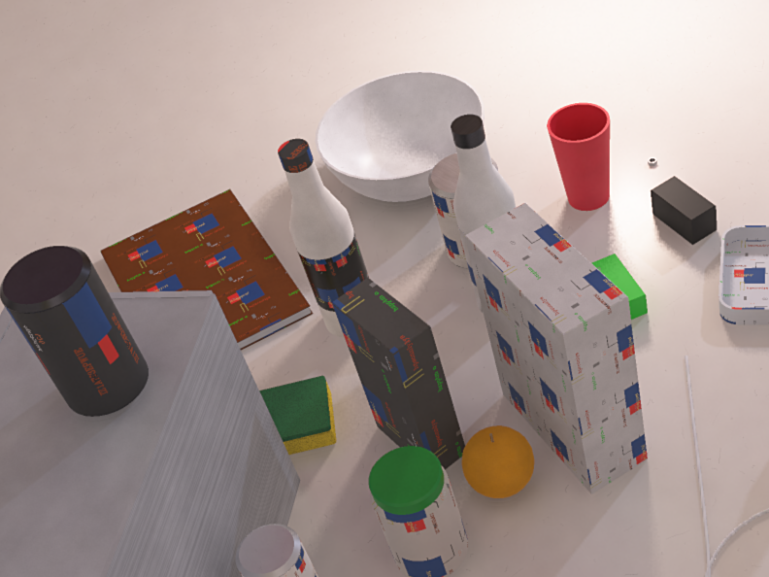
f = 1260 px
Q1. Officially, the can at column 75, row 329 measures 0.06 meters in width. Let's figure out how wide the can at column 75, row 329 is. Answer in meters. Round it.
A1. 0.06 meters.

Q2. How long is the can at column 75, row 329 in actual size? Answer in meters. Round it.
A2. 0.12 meters.

